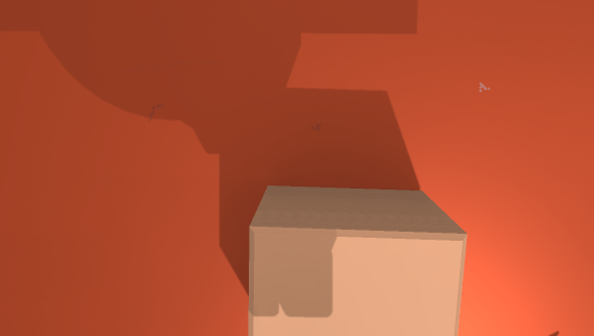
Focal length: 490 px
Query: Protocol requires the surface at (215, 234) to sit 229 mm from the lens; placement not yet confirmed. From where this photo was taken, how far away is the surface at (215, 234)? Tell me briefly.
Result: Roughly 166 mm.
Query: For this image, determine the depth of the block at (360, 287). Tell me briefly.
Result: Roughly 115 mm.
